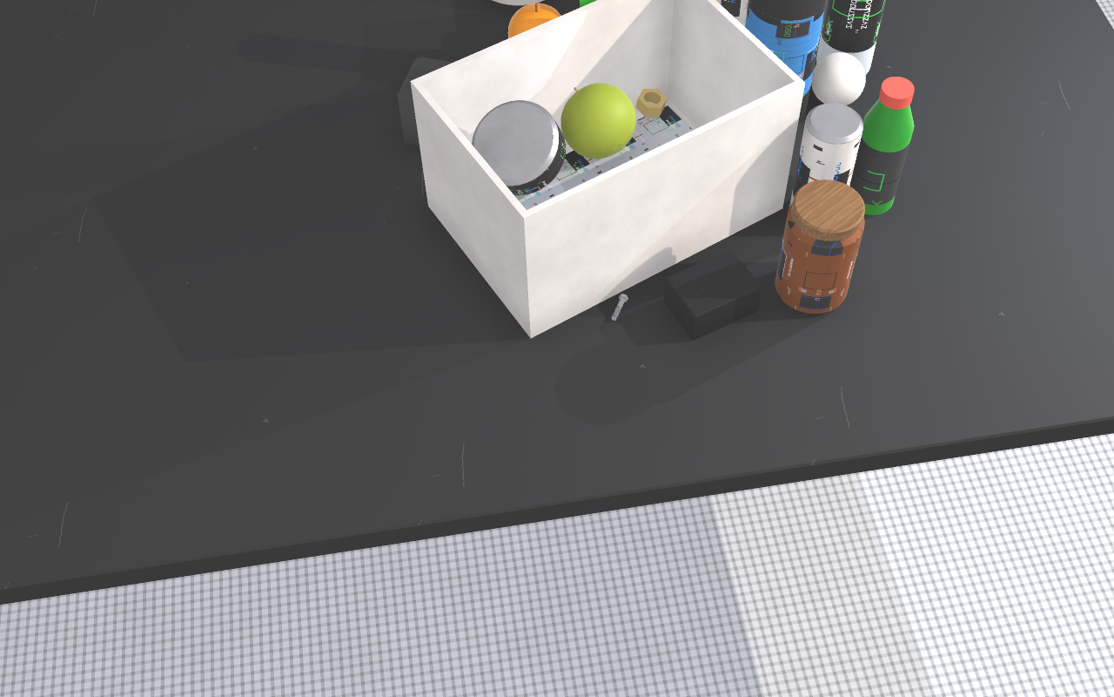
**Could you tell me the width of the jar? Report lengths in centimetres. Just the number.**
6.7

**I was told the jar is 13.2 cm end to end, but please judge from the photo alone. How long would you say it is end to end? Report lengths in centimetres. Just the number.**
12.9

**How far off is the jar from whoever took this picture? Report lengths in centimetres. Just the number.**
117.2

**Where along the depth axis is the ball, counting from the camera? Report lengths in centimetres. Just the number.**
137.6

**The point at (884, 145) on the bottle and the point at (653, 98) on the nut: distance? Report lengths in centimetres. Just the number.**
23.1

